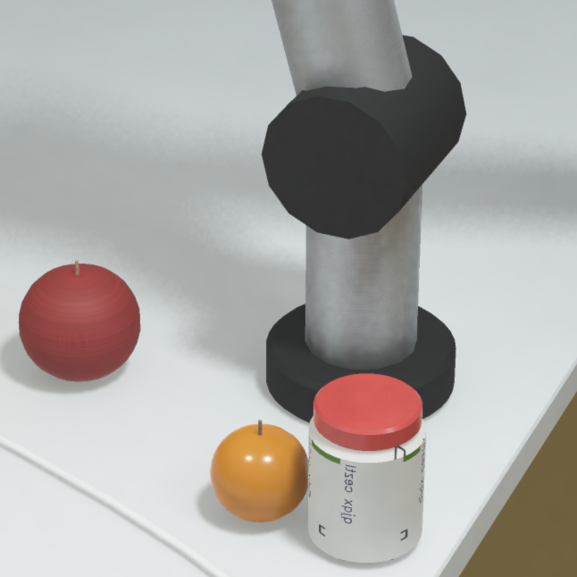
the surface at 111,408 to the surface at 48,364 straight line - 5cm.
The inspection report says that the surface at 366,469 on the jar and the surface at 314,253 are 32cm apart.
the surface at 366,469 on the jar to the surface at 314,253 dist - 32cm.
